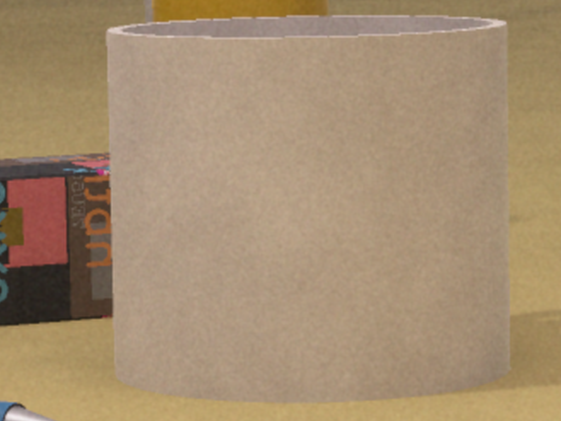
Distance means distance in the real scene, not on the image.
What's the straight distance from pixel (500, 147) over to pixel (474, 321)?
About 39 mm.

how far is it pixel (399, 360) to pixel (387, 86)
~58 mm

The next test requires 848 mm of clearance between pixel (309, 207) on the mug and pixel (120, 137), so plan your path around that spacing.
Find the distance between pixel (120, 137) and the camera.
It's roughly 694 mm from the lens.

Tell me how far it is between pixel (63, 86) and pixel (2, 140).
That's roughly 311 mm.

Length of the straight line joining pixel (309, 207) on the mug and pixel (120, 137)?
It comes to 51 mm.

